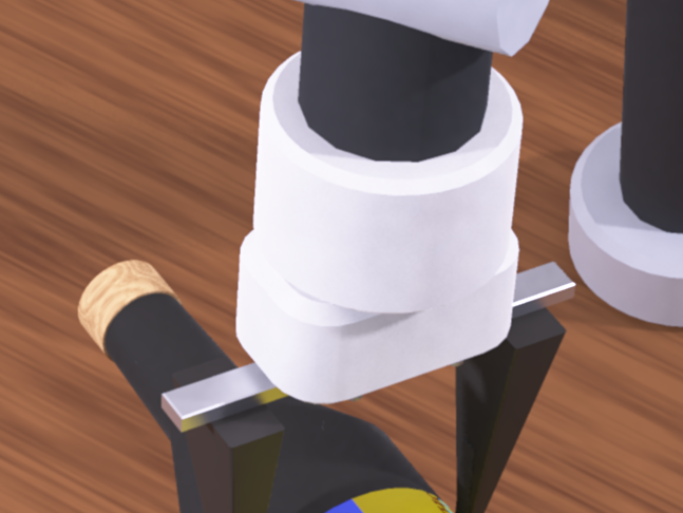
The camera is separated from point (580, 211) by 169.6 centimeters.
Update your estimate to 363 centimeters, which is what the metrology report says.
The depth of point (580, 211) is 363 centimeters.
